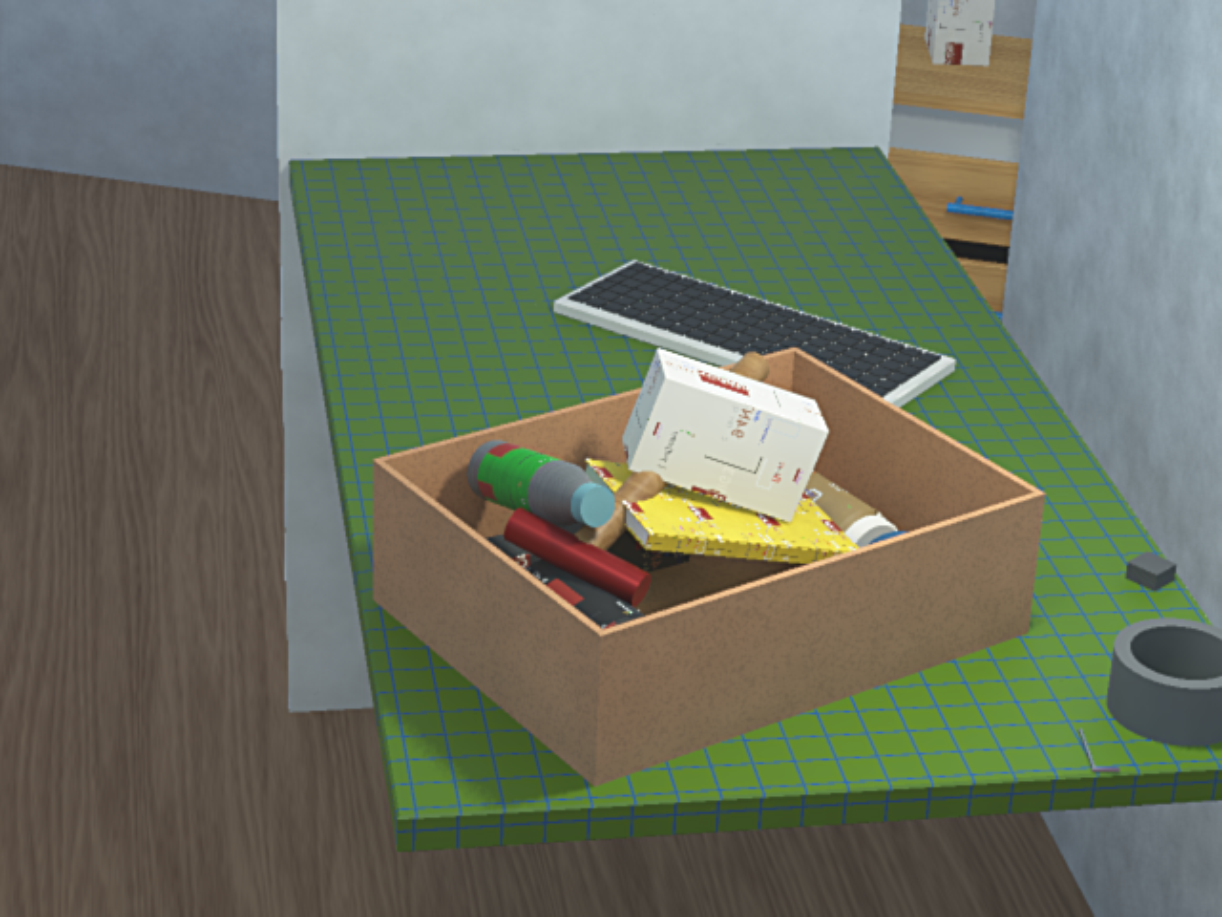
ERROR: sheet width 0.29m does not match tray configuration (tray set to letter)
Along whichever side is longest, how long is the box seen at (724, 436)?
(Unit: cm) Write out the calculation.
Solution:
Depth ≈ 206.5 cm
Endpoints: (634, 406), (814, 466)
Span in pixels = √((814 - 634)² + (466 - 406)²) = 190 px
Focal length ≈ 2760 px
Physical span = depth × span in pixels / focal length = 206.5 × 190 / 2760 = 14.2 cm
